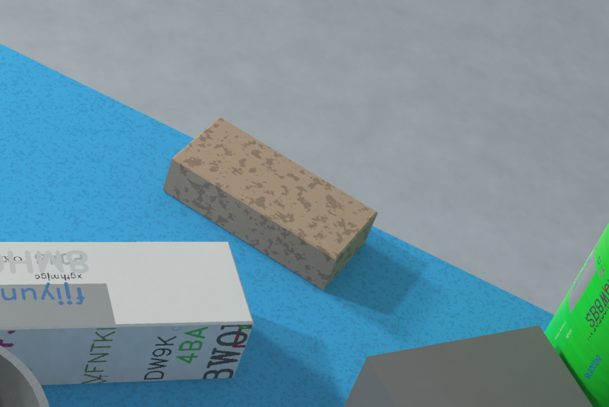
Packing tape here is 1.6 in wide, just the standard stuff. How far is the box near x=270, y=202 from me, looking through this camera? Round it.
It's about 26 in away.
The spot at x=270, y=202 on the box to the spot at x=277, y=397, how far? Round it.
Somewhere around 4 in.
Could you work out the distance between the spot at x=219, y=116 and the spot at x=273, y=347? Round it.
Close to 58 in.
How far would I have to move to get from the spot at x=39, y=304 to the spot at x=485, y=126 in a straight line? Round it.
About 68 in.
